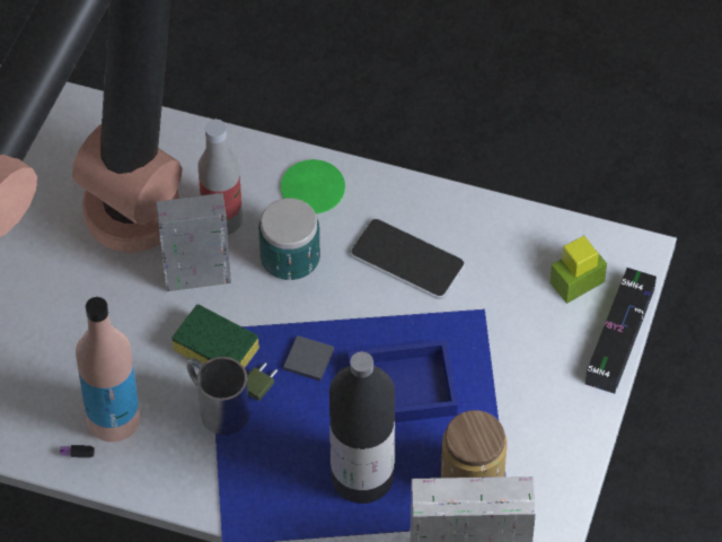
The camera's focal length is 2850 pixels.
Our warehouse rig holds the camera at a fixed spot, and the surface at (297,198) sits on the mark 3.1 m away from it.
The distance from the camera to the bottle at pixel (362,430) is 2.77 m.
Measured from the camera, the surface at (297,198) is 3.1 m away.
